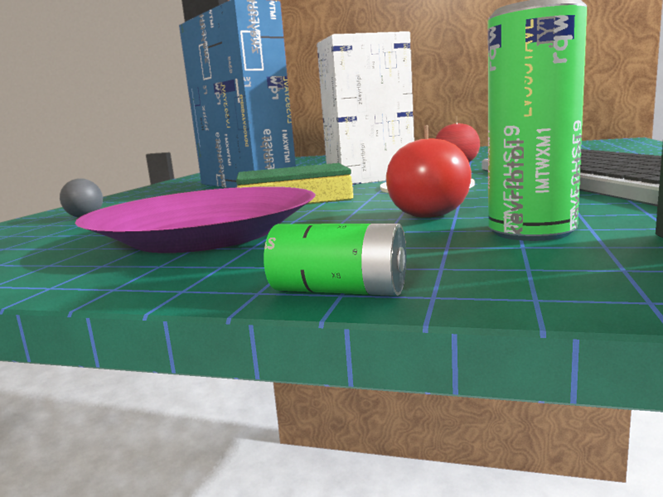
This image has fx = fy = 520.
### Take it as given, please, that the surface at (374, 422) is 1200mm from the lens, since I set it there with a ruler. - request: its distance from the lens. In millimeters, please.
1200mm.

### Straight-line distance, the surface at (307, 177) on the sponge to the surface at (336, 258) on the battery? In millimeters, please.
272mm.

